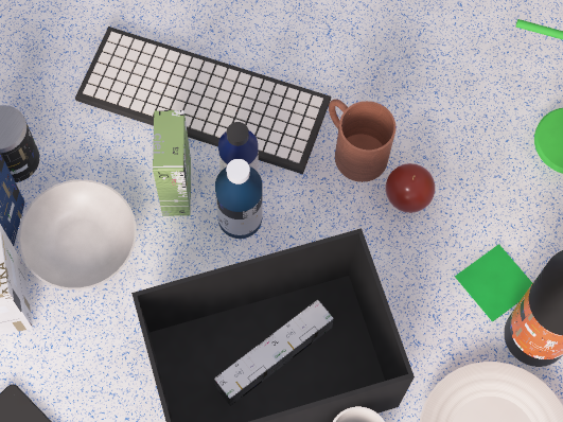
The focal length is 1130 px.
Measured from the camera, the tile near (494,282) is 5.2ft away.
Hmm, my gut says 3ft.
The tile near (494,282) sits 5.2ft from the camera.
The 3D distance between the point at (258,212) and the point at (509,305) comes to 1.2ft.
